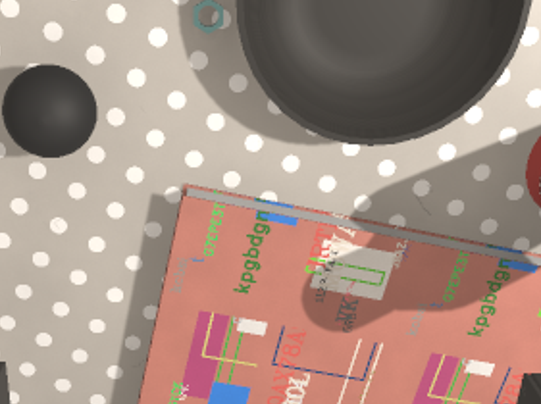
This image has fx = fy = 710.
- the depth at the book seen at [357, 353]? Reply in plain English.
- About 0.356 m.
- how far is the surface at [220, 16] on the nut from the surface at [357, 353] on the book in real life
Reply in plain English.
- Estimated: 0.176 m.
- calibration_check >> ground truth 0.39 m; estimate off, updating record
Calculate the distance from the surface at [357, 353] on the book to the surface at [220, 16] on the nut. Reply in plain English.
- It comes to 0.39 m.
